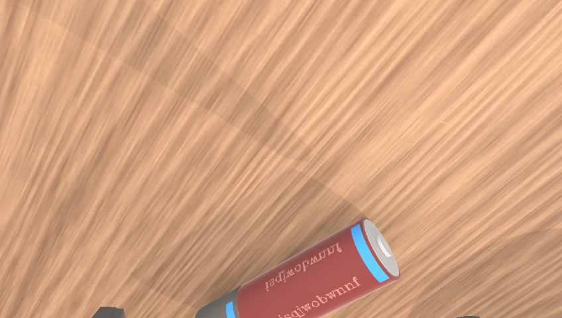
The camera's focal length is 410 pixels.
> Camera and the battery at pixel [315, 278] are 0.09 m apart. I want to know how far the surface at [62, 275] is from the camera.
0.108 m
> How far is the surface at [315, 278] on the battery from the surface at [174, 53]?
0.055 m
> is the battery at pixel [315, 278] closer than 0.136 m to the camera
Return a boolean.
True
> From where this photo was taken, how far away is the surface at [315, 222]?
0.098 m
